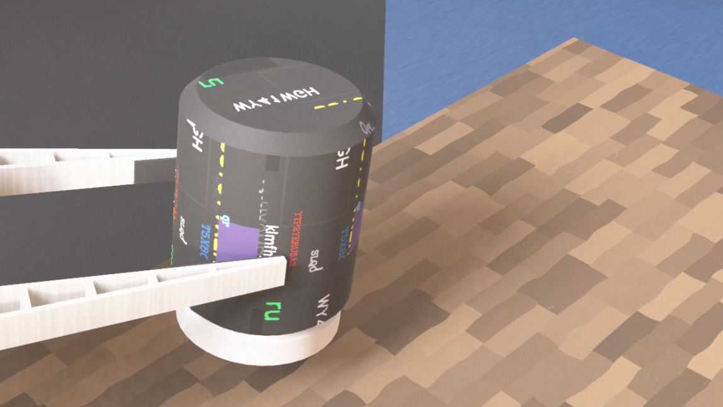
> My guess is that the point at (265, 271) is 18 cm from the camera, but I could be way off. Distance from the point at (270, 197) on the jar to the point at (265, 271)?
2.7 cm.
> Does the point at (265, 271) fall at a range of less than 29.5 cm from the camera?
No.
